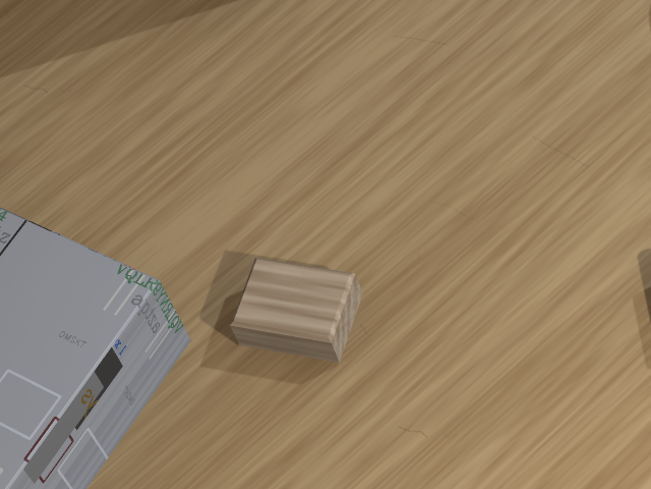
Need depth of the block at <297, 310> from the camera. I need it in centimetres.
67.8 cm
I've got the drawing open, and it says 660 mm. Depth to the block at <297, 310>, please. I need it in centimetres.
66 cm
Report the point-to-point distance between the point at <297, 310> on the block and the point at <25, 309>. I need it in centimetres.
9 cm
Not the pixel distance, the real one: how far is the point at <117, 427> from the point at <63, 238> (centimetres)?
6.6 cm
